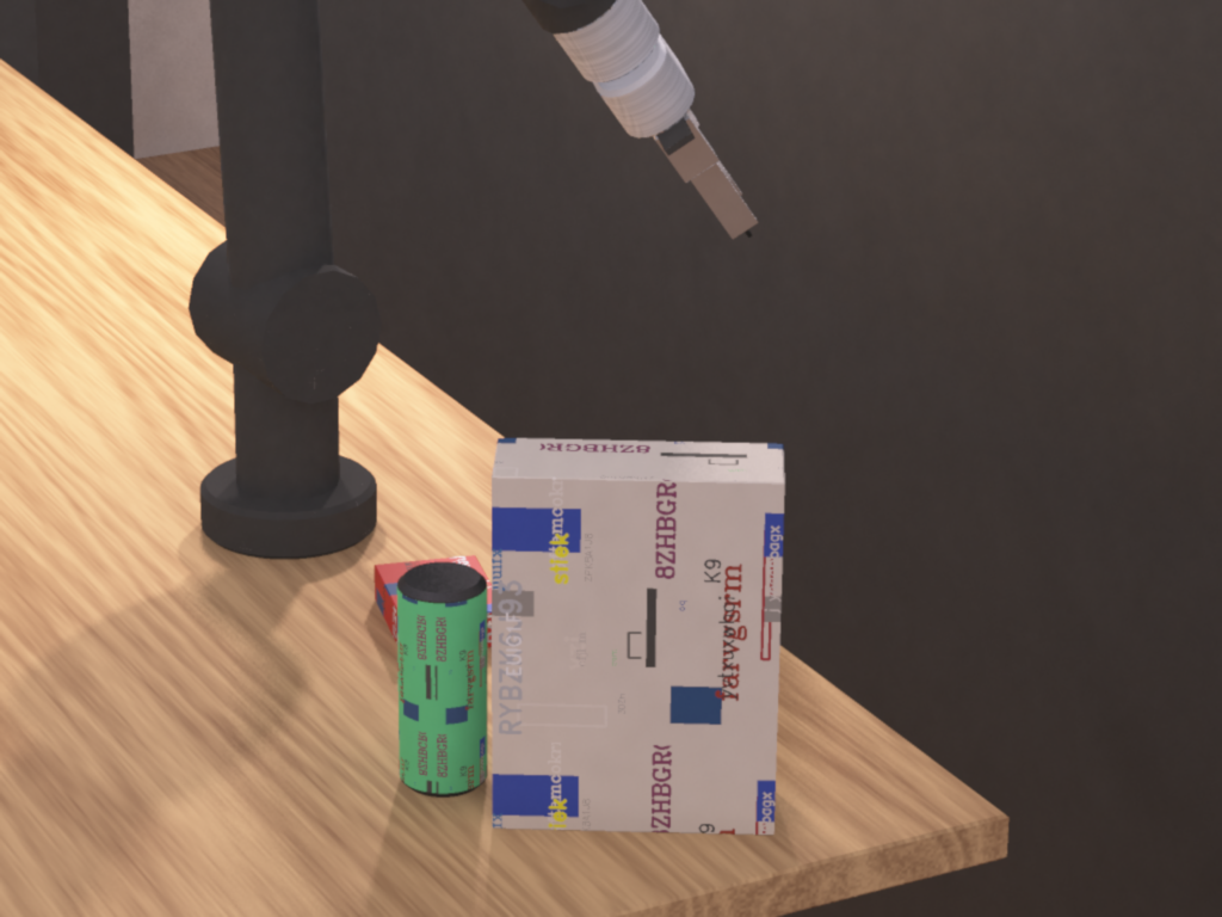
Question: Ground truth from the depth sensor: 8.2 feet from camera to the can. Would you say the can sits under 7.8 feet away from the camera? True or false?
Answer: False

